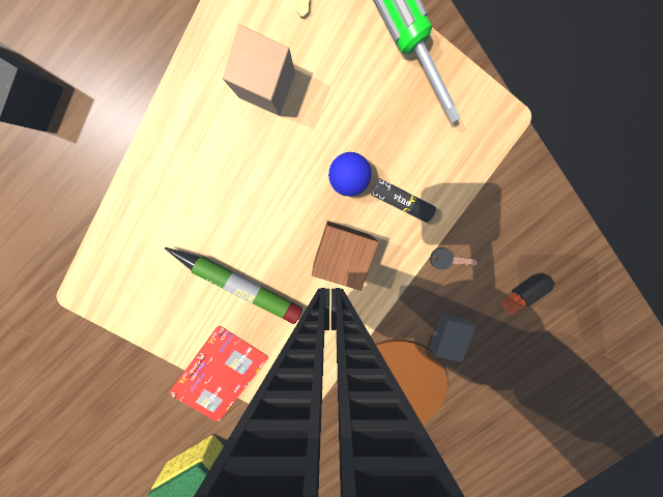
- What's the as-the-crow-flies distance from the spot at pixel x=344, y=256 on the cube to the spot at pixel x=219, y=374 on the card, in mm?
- 166 millimetres
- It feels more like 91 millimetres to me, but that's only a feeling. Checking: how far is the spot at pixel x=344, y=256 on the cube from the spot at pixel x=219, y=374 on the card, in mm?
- 166 millimetres
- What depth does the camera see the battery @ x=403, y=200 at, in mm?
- 190 millimetres
